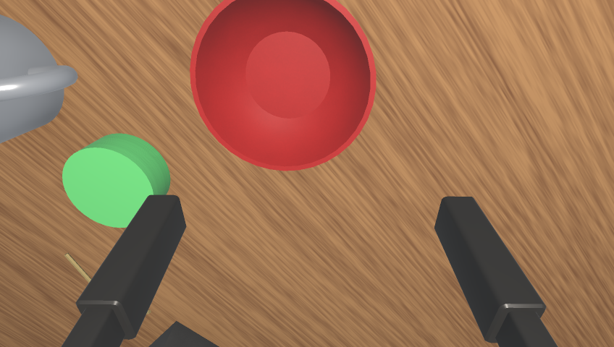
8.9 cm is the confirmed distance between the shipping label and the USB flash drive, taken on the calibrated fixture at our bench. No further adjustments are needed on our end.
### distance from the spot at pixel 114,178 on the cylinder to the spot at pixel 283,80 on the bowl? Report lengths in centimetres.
~12.7 cm

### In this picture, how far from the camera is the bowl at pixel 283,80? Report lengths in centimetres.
~21.2 cm

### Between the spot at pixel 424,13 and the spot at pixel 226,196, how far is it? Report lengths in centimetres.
~17.8 cm

